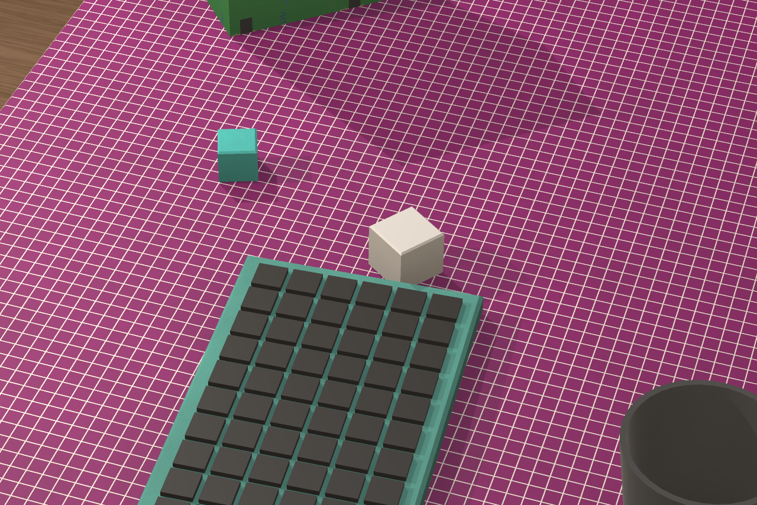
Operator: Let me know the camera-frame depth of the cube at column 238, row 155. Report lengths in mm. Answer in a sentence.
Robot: Relative to the camera, the cube at column 238, row 155 sits at a depth of 1162 mm.
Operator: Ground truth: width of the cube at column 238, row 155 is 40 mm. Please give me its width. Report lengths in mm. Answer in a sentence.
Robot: Edge to edge, the cube at column 238, row 155 spans 40 mm.
